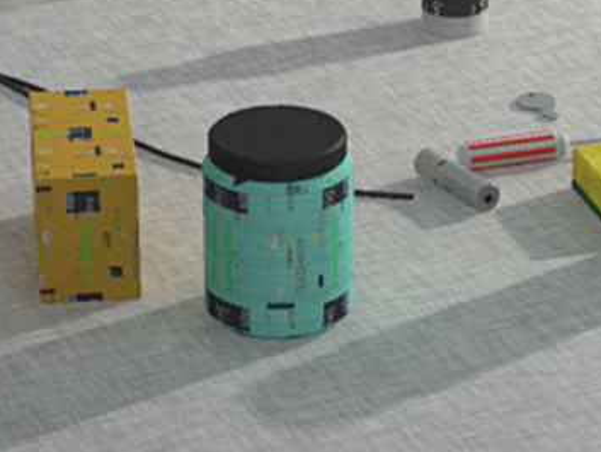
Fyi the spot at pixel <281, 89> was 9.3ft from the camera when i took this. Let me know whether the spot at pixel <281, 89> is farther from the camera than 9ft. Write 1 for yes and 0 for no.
1
